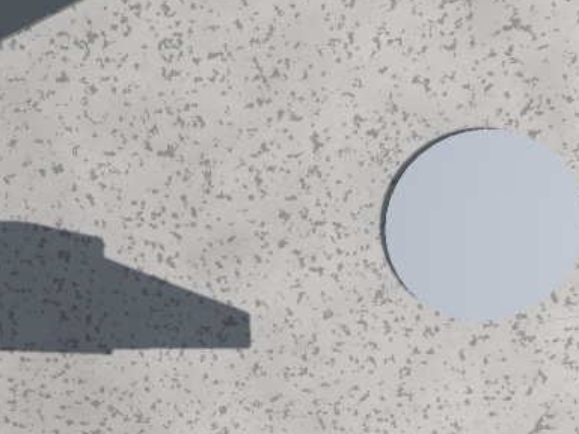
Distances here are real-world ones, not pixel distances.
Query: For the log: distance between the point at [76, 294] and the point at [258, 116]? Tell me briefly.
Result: I'd say 5 inches.
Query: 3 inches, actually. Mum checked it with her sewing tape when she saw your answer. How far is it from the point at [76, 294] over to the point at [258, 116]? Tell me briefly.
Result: From what you told me, 3 inches.
